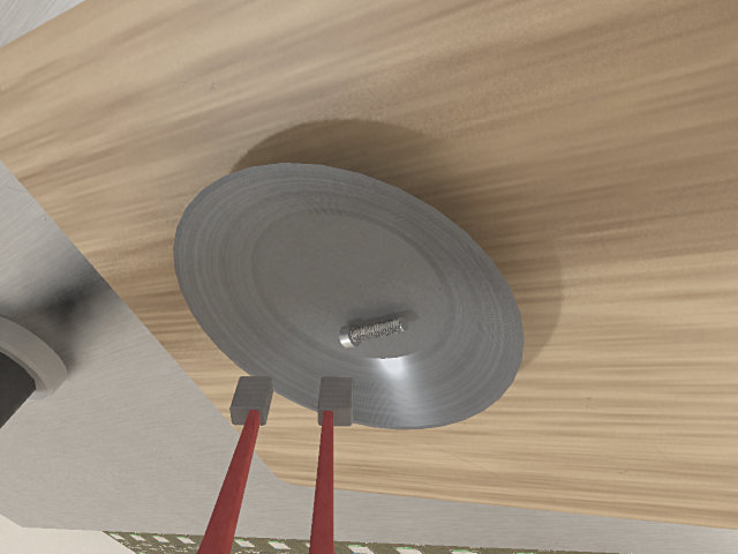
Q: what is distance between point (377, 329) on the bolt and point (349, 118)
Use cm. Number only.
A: 10.9
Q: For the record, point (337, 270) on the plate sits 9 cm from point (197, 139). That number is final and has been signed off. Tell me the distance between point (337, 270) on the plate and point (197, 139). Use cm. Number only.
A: 9
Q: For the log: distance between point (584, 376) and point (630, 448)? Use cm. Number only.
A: 6.5
